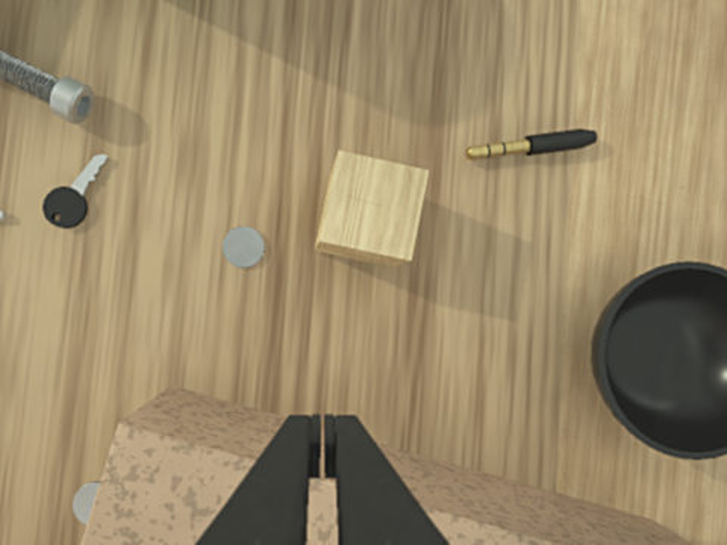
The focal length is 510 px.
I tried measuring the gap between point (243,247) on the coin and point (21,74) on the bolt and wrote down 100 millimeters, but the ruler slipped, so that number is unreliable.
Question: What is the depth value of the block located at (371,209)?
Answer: Roughly 205 millimeters.

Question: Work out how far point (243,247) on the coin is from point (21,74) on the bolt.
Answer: The distance is about 122 millimeters.

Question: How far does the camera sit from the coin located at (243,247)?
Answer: About 231 millimeters.

